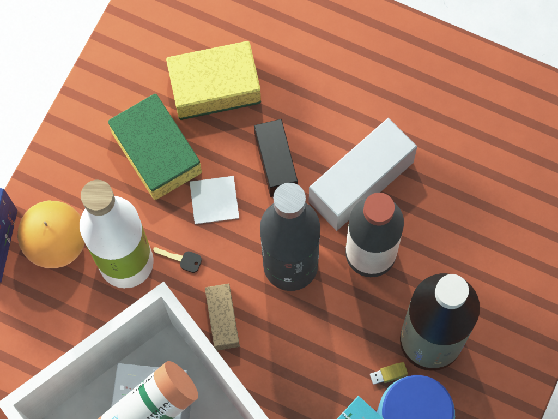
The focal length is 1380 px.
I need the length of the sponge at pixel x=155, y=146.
0.1 m
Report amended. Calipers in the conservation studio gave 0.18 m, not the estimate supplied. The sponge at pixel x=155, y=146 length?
0.18 m
